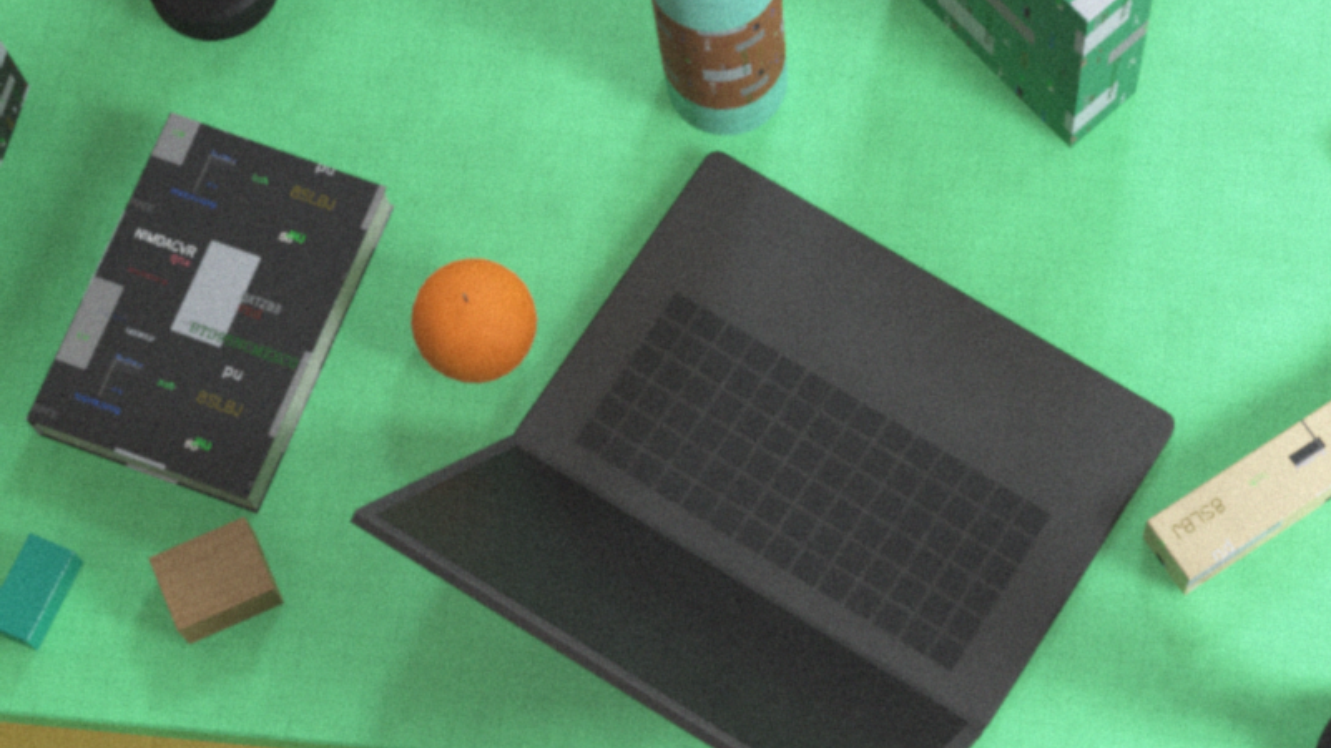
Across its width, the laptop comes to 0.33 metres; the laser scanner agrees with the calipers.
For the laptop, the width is 0.33 metres.
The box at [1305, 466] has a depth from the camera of 1.82 metres.
